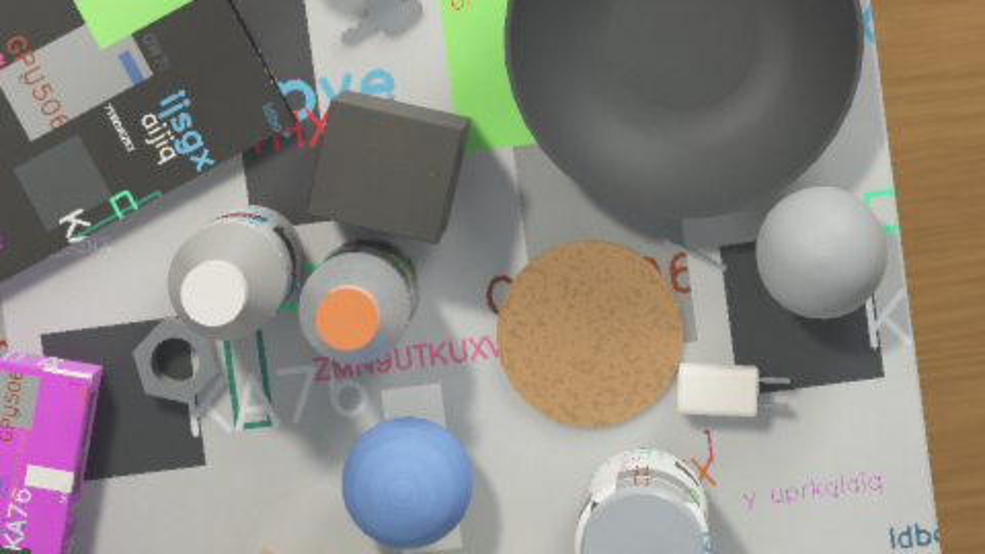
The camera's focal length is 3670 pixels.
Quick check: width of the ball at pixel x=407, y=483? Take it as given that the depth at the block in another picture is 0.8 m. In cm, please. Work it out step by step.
Distance ≈ 184.8 cm
Opposite edges: (361, 529), (452, 437)
Size in pixels = √((452 − 361)² + (529 − 437)²) = 129 px
Physical size = distance × size in pixels ÷ focal length = 184.8 × 129 ÷ 3670 = 6.5 cm
